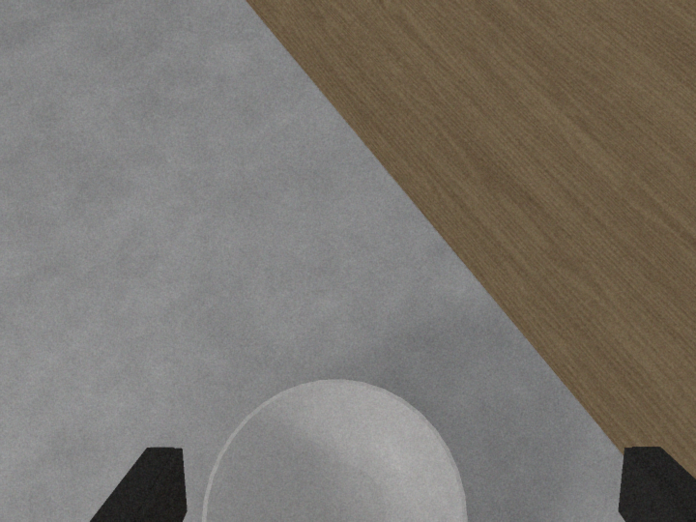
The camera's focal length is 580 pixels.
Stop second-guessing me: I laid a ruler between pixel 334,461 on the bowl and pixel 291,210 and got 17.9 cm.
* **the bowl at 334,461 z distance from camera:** 34.6 cm
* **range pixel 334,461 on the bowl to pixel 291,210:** 17.9 cm
